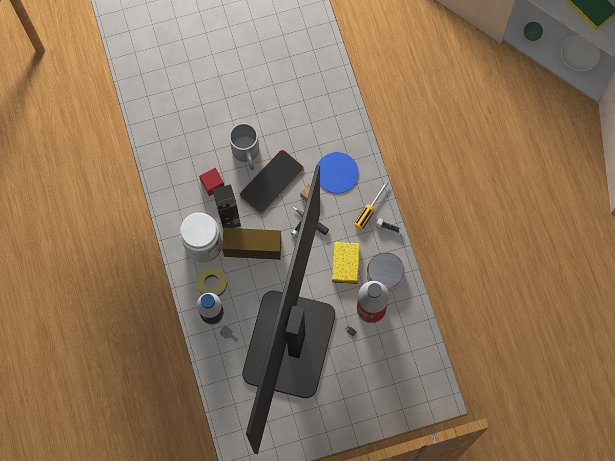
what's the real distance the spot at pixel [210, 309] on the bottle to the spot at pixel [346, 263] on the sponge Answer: Approximately 1.1 feet
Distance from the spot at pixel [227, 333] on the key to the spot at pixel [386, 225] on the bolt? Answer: Approximately 1.4 feet
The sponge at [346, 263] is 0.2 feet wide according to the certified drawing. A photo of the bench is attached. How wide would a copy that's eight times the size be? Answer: 1.6 feet
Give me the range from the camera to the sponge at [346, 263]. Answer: Approximately 10.3 feet
